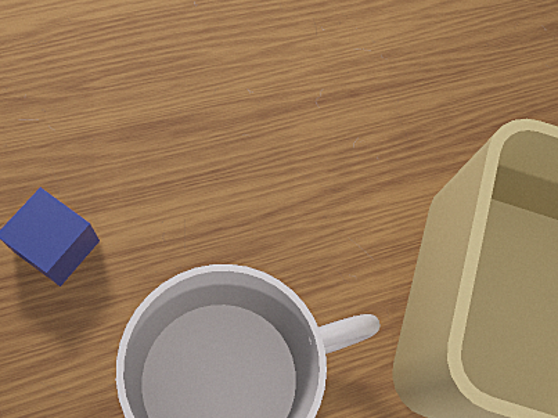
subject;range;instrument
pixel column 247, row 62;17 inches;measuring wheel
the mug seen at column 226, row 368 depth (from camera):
14 inches.
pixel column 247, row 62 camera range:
17 inches.
